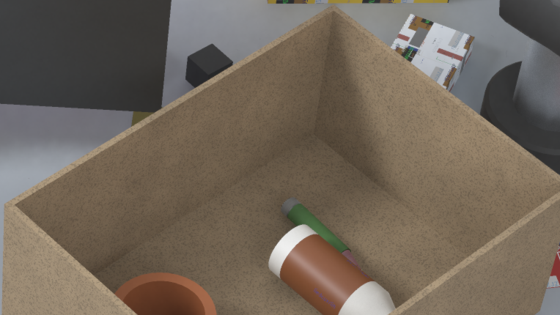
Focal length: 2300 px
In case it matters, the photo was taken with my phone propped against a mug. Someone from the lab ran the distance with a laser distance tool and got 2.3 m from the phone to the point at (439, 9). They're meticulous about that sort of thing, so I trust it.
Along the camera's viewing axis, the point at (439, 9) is 2.3 m out.
